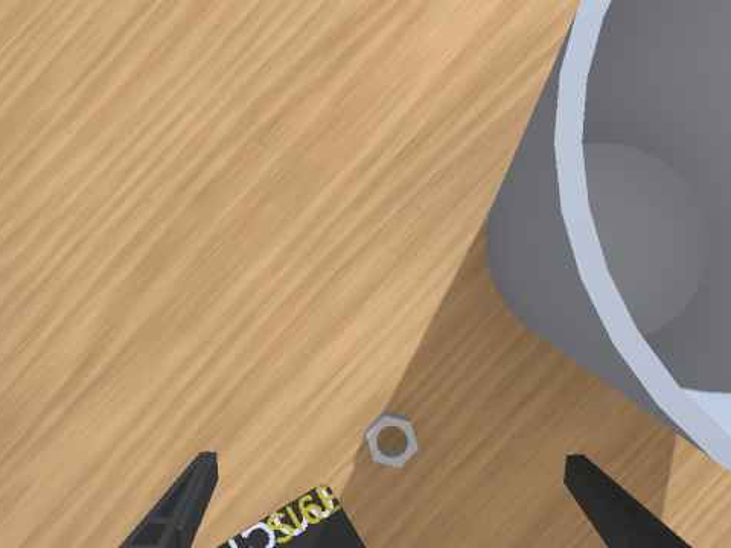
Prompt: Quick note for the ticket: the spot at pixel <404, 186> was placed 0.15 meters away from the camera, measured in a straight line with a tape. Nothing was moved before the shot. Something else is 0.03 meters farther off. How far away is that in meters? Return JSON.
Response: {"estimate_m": 0.18}

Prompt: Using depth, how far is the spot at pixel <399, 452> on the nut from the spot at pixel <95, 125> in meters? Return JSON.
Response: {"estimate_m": 0.136}

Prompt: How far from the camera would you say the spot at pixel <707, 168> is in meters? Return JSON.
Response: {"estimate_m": 0.137}

